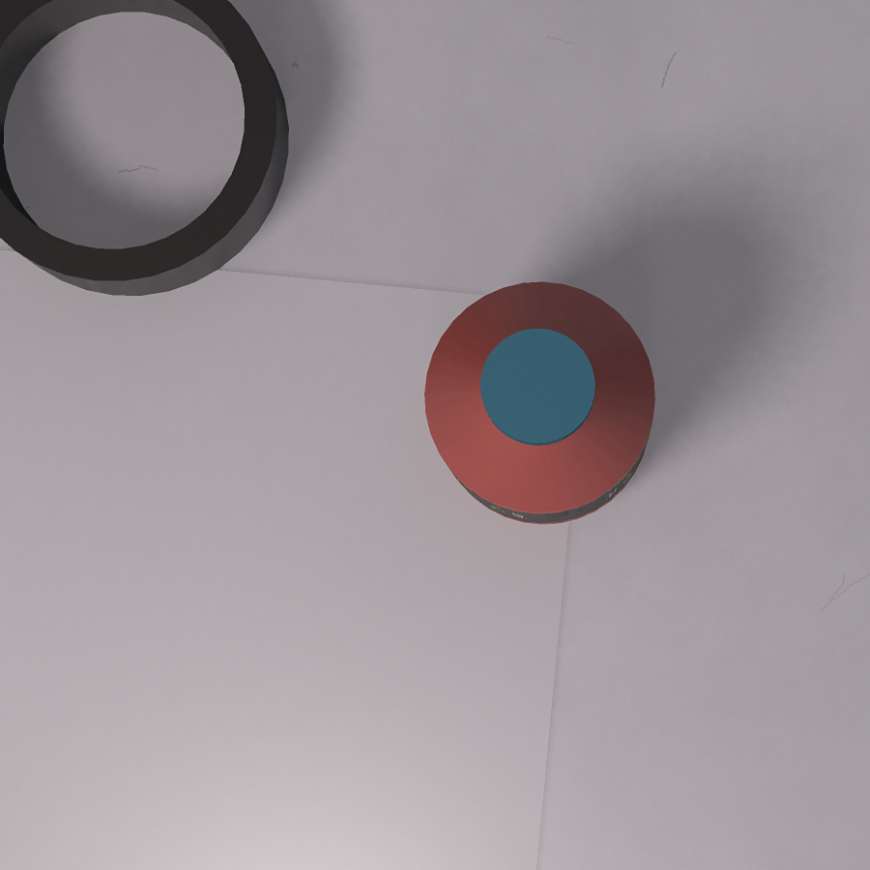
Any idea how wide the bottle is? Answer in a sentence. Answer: The physical width of the bottle comes out to 6.2 centimeters.
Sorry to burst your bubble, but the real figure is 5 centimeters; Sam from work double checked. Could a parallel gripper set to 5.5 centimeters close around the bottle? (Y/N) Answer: Y.
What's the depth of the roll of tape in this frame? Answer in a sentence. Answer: The range from the camera to the roll of tape is 95.2 centimeters.
